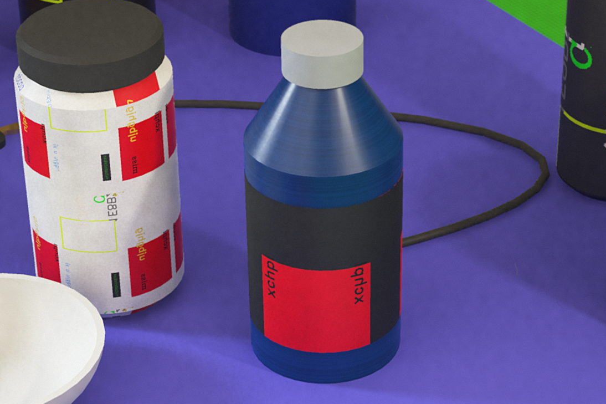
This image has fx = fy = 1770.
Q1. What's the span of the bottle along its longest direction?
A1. 141 mm

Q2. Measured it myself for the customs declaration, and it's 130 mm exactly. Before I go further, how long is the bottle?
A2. 130 mm

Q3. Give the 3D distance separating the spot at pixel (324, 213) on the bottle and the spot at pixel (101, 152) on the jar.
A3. 87 mm

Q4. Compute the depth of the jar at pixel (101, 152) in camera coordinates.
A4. 623 mm

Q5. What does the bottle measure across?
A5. 54 mm

